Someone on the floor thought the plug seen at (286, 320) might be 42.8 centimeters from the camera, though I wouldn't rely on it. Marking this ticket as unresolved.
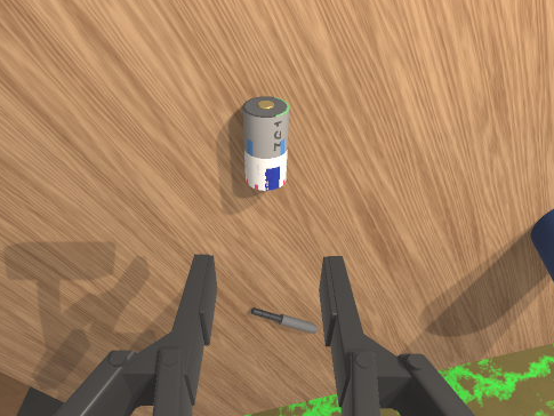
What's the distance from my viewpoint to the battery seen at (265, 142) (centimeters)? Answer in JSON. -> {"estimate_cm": 21.4}
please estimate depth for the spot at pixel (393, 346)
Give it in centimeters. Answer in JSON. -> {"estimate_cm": 41.1}
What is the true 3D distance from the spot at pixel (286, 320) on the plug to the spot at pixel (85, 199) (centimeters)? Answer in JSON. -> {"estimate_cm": 20.3}
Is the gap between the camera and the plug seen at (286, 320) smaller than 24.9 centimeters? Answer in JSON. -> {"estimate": false}
